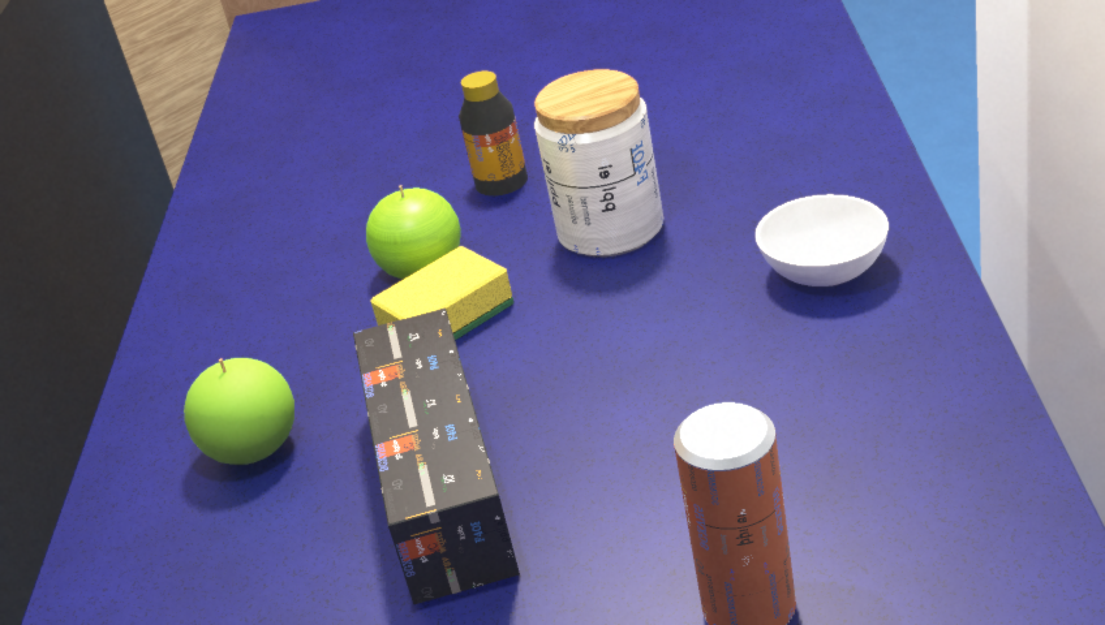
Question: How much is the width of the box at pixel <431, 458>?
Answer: 66mm.

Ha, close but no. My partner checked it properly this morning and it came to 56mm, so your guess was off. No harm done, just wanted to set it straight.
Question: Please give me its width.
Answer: 56mm.

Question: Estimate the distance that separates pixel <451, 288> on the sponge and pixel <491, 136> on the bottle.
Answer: 162mm.

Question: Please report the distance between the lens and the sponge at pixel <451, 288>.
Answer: 951mm.

